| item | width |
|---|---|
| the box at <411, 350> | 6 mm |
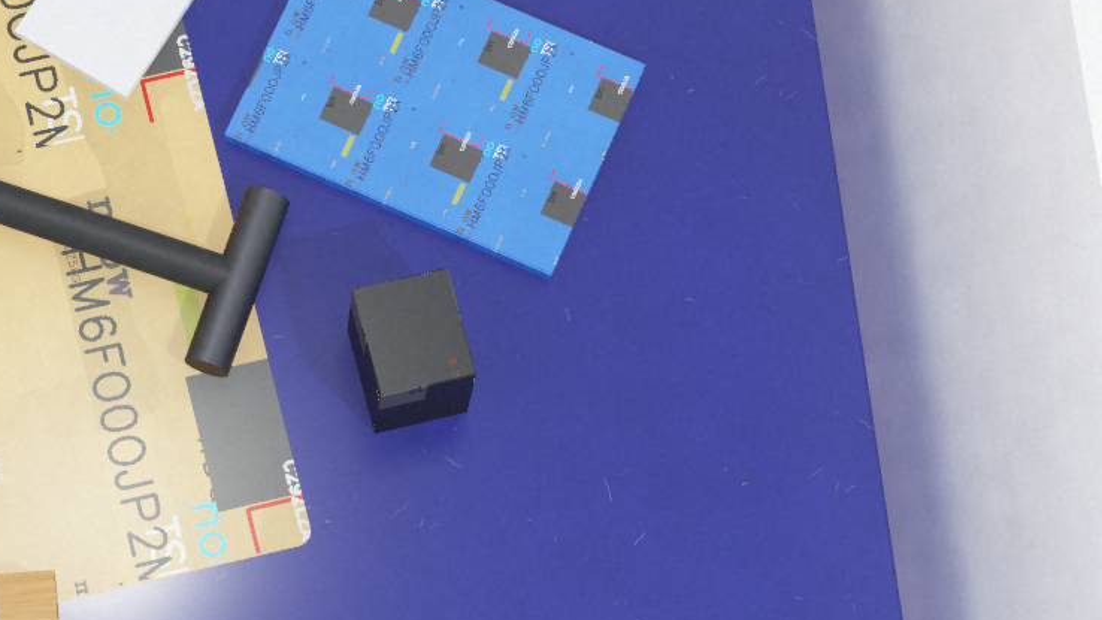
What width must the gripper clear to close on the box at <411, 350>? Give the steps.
6 mm can't be right, so I'll go by the picture.
Distance from the camera ≈ 213.6 cm
Opposite edges: (357, 363), (464, 336)
Size in the image = √((464 − 357)² + (363 − 336)²) = 110 px
Focal length ≈ 3820 px
Actual size = distance from the camera × size in the image / focal length = 213.6 × 110 / 3820 = 6.2 cm
